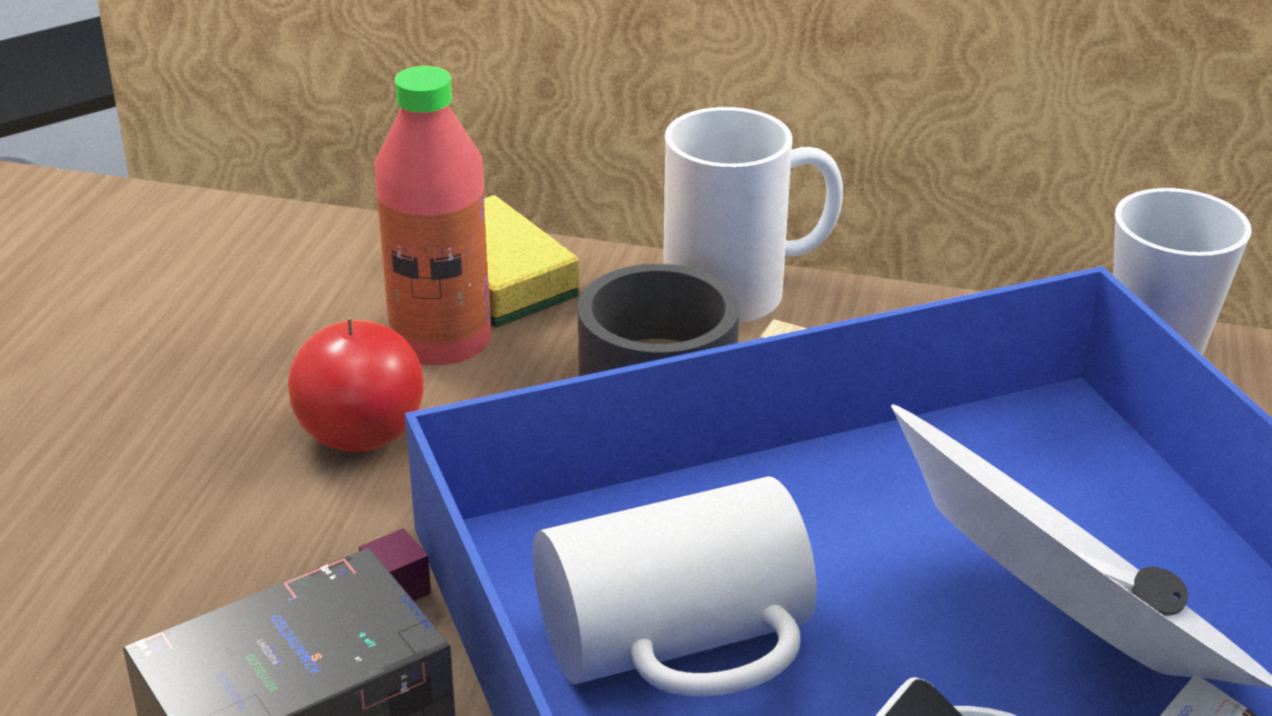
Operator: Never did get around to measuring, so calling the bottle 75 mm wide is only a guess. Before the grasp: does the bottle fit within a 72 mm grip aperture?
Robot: yep
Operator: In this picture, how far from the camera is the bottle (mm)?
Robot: 990
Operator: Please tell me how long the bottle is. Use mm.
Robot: 176
